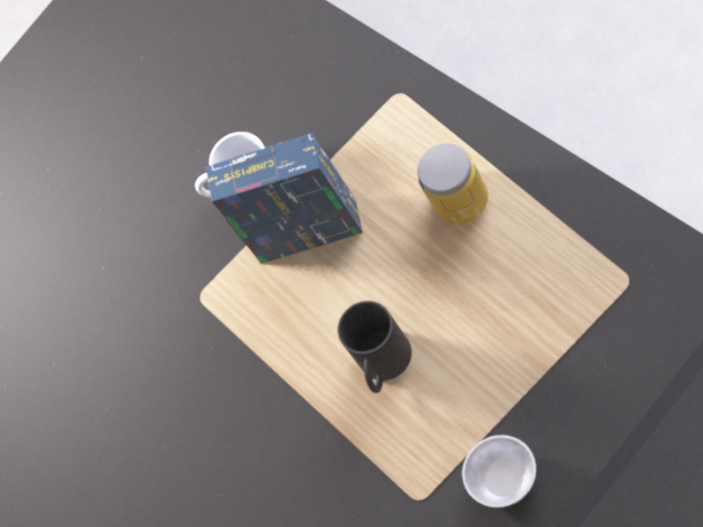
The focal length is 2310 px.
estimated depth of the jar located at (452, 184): 10.6 ft
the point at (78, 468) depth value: 10.9 ft
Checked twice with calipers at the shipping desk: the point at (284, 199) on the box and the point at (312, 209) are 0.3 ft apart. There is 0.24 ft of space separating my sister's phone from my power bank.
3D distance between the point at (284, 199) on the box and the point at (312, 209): 0.3 ft
